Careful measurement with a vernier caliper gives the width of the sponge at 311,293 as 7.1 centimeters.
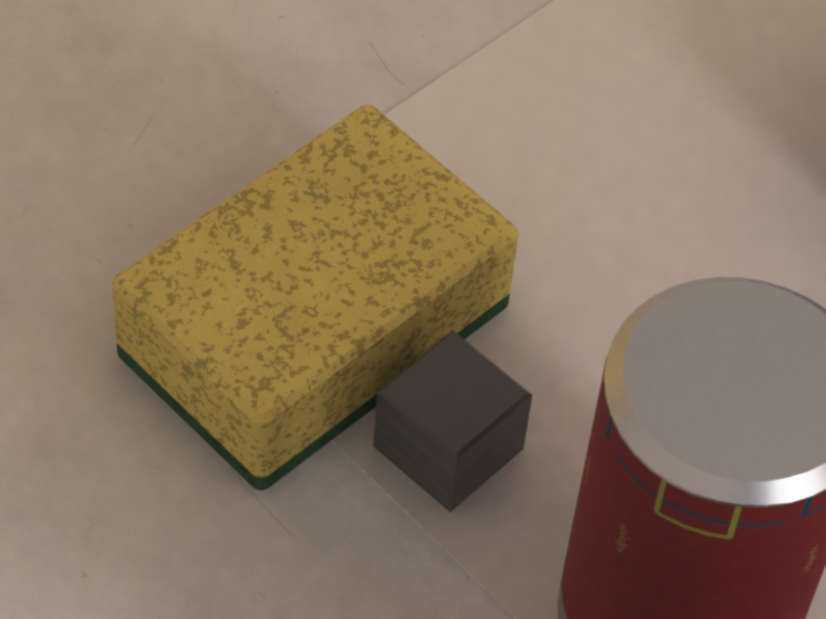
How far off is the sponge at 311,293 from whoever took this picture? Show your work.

Physical size ≈ 7.1 cm (your figure)
Opposite edges: (240, 190), (387, 383)
Size in pixels = √((387 - 240)² + (383 - 190)²) = 243 px
Focal length ≈ 2500 px
Distance from the camera = focal length · physical size / size in pixels = 2500 · 7.1 / 243 = 73.0 cm
